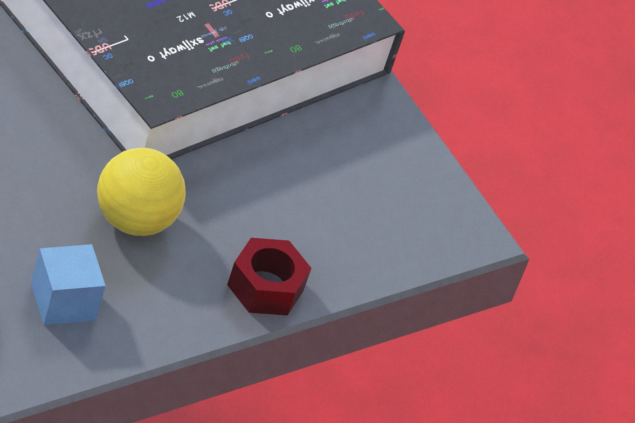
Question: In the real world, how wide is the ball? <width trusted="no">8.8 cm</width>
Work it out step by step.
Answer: Distance from the camera ≈ 121.3 cm
Endpoints: (102, 172), (180, 211)
Size in pixels = √((180 − 102)² + (211 − 172)²) = 87 px
Focal length ≈ 3260 px
Actual size = distance from the camera × size in pixels ÷ focal length = 121.3 × 87 ÷ 3260 = 3.2 cm
